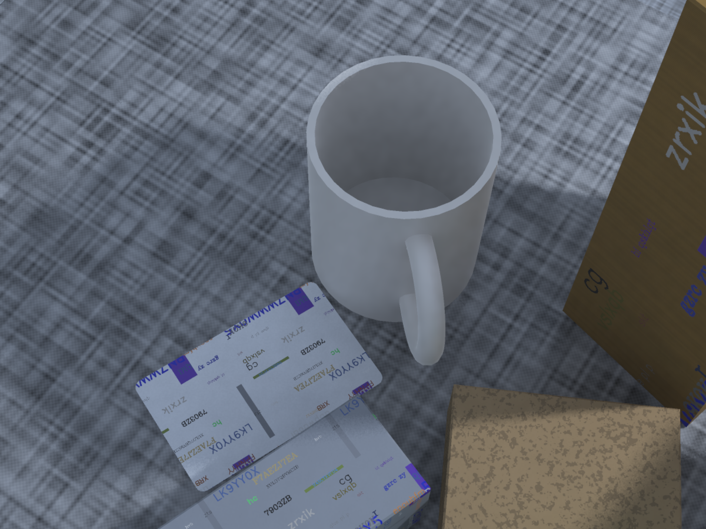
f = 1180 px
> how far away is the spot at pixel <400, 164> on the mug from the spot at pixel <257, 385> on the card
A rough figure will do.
11 centimetres
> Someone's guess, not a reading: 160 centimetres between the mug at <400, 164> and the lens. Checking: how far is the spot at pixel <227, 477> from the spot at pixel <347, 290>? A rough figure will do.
9 centimetres
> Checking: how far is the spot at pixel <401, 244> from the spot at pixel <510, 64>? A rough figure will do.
16 centimetres
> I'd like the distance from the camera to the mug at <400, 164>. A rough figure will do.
50 centimetres
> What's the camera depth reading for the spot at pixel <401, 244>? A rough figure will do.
43 centimetres
